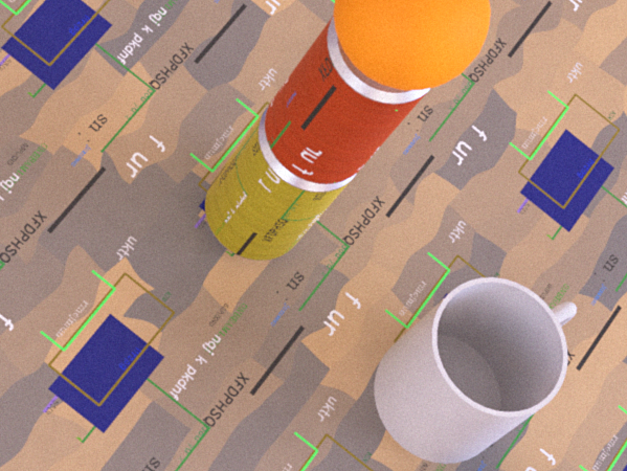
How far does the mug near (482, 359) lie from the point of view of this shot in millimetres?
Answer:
It's 1442 mm away.
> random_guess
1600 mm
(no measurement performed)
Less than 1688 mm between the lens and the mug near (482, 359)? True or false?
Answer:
True
